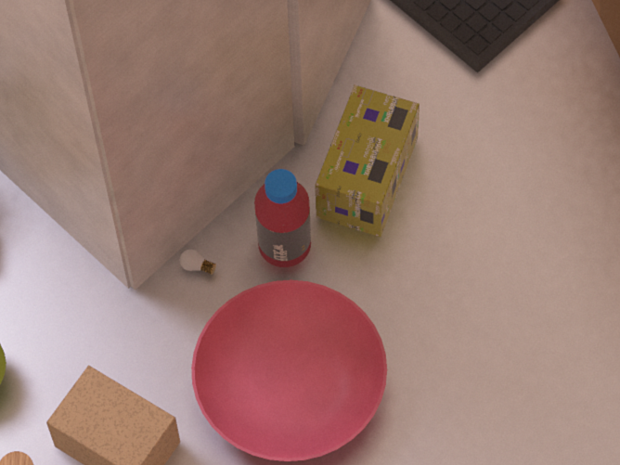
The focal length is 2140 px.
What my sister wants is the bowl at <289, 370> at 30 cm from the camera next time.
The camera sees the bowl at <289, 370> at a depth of 205 cm.
